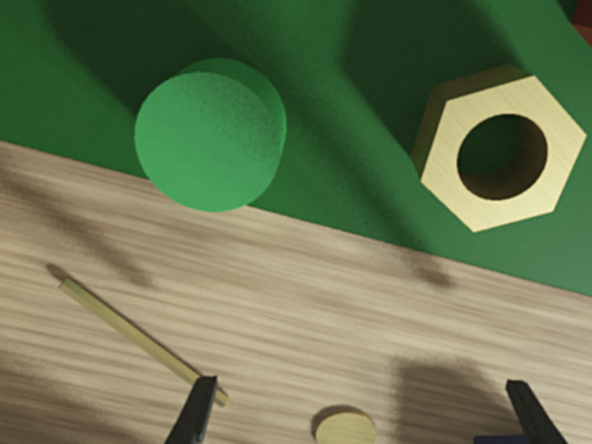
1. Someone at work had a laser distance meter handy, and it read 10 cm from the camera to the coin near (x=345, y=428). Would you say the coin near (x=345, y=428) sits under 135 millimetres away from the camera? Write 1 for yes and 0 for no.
1
